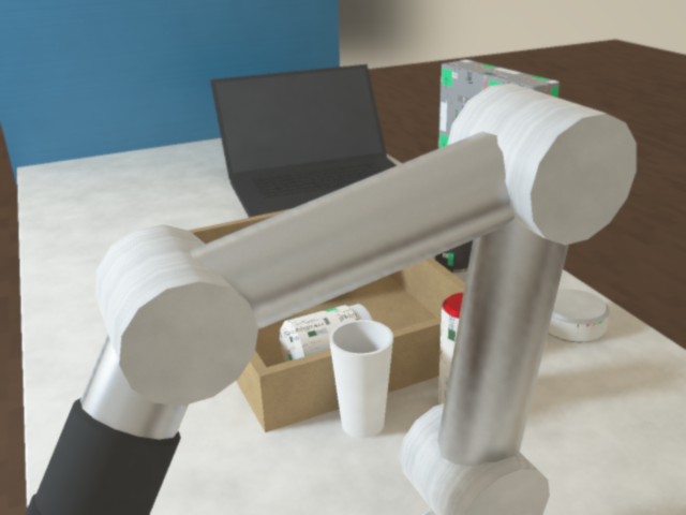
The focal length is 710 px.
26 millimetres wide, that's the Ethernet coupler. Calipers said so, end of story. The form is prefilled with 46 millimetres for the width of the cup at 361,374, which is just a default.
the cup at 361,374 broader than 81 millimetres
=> Nope.
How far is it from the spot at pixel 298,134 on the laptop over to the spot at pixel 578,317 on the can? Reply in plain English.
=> Straight line: 791 millimetres.
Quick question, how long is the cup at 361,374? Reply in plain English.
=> 125 millimetres or so.
